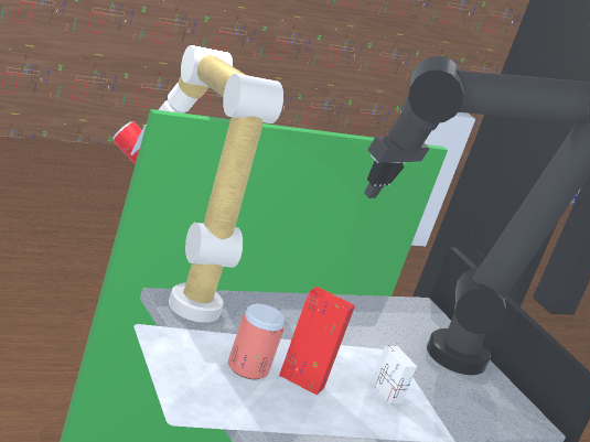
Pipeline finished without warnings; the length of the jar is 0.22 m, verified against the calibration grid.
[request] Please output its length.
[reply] 0.22 m
